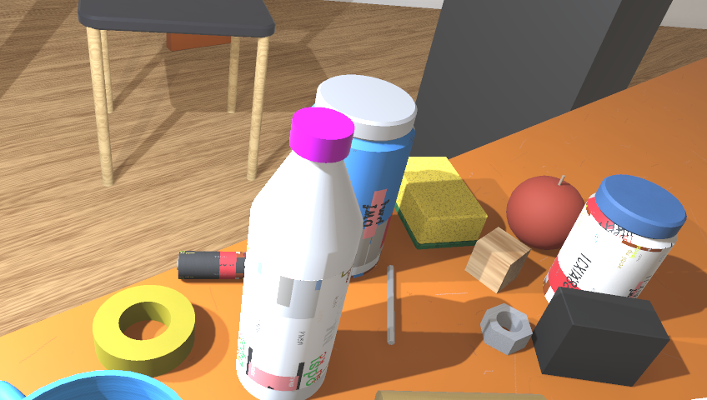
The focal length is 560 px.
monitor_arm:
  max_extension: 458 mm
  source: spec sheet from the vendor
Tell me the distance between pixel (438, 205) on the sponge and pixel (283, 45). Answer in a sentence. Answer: Measured point to point, pixel (438, 205) on the sponge and pixel (283, 45) are 2069 mm apart.
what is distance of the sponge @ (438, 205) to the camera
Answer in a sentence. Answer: The distance between the lens and the sponge @ (438, 205) is 495 mm.
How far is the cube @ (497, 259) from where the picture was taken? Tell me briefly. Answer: Measured from the camera, the cube @ (497, 259) is 461 mm away.
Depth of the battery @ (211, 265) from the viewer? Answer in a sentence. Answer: The z-distance from the camera to the battery @ (211, 265) is 416 mm.
